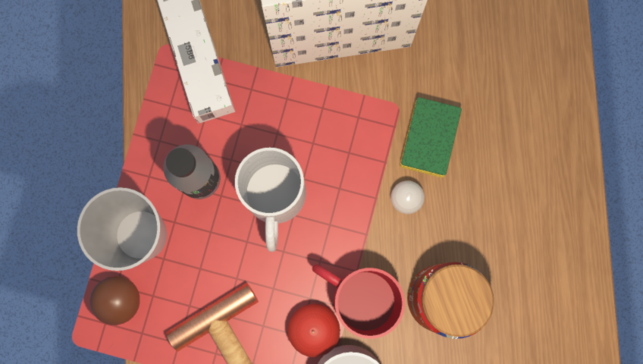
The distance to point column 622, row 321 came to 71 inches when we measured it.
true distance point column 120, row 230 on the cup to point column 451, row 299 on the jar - 16 inches
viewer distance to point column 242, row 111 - 38.3 inches
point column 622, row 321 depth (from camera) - 71 inches
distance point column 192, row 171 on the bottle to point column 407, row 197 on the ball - 10 inches
